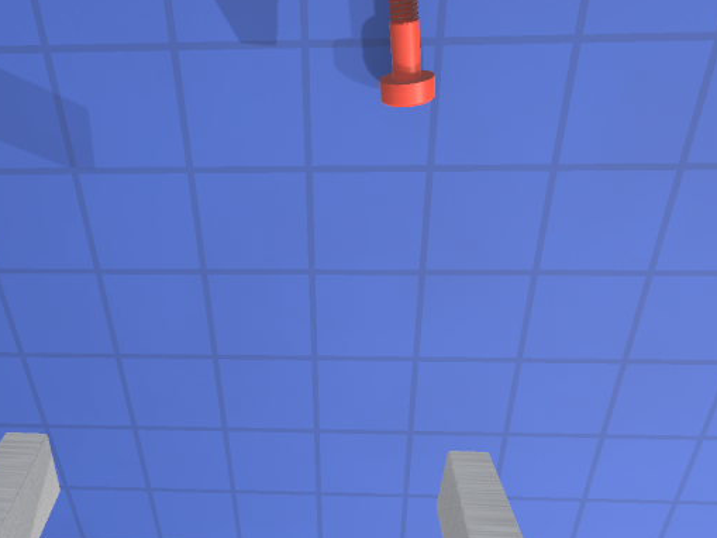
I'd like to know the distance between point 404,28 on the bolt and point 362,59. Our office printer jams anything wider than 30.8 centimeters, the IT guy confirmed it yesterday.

1.9 centimeters

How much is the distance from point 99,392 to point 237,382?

5.6 centimeters

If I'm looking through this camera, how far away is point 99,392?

24.3 centimeters

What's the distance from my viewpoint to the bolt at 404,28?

16.5 centimeters

